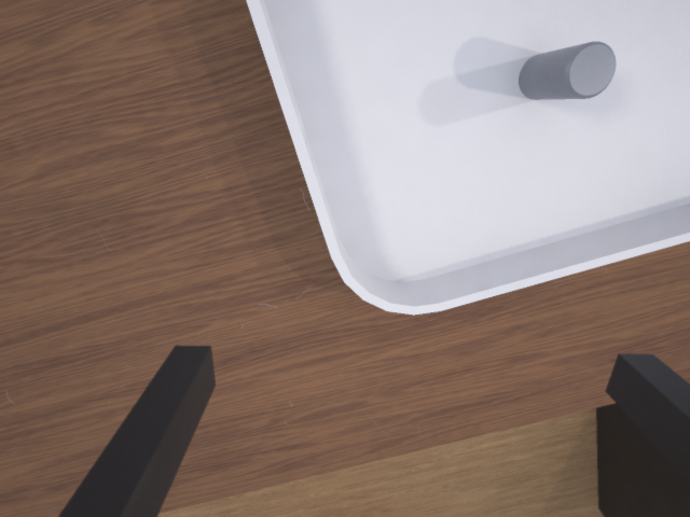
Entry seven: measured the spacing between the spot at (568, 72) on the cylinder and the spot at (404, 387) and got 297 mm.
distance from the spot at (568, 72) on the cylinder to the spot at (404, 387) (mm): 297
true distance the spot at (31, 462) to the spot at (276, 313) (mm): 309
